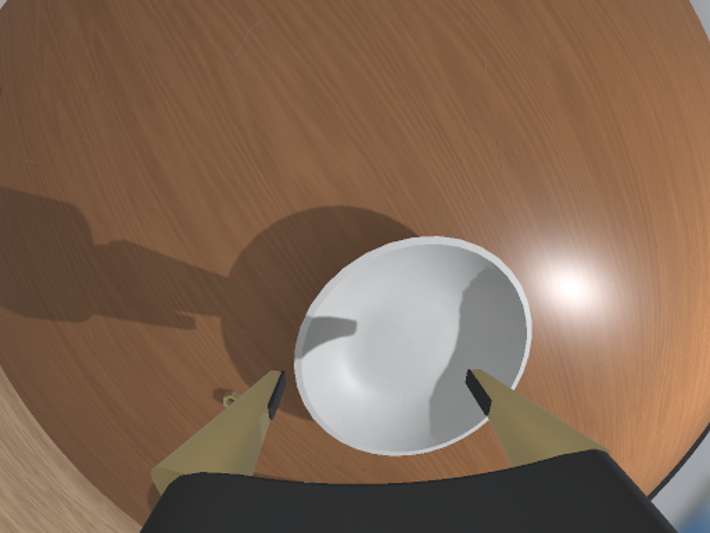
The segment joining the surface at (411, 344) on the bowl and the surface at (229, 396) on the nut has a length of 99mm.
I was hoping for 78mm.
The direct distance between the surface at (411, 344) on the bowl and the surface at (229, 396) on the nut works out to 99mm.
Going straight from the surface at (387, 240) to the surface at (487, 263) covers 46mm.
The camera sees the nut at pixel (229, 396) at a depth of 145mm.
